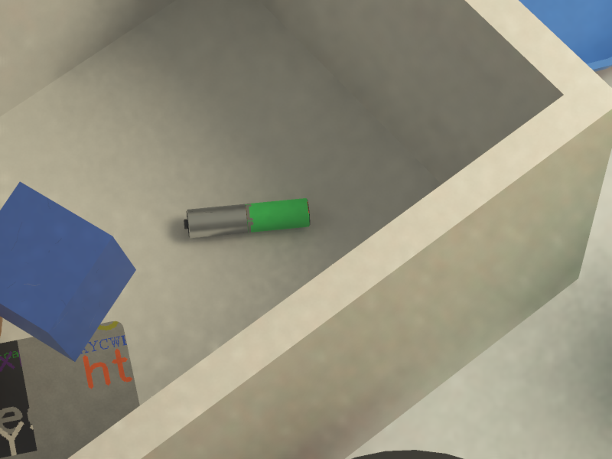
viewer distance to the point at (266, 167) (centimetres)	81.2
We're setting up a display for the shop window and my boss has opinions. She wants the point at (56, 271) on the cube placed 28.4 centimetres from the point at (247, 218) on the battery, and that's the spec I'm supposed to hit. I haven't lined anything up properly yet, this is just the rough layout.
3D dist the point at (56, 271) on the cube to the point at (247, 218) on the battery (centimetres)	11.6
